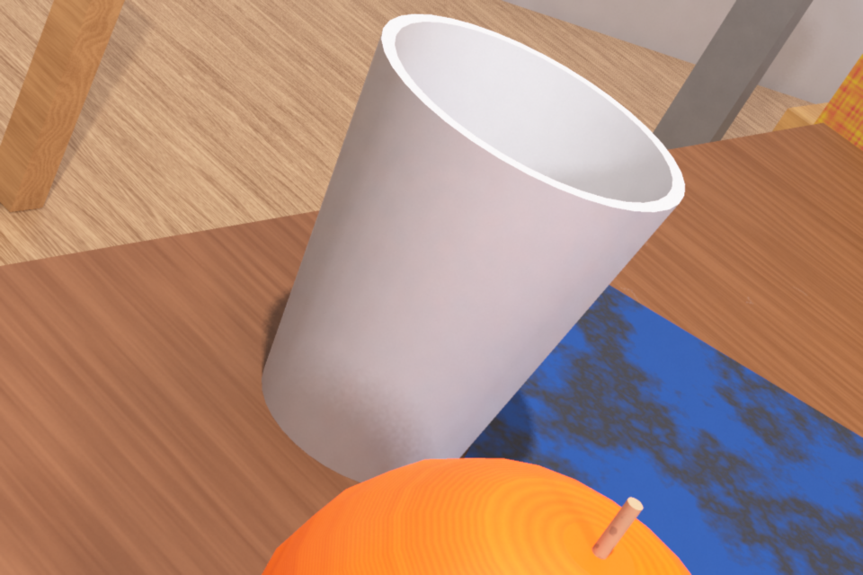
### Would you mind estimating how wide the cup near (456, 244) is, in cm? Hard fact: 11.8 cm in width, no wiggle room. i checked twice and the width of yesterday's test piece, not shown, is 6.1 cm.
11.8 cm

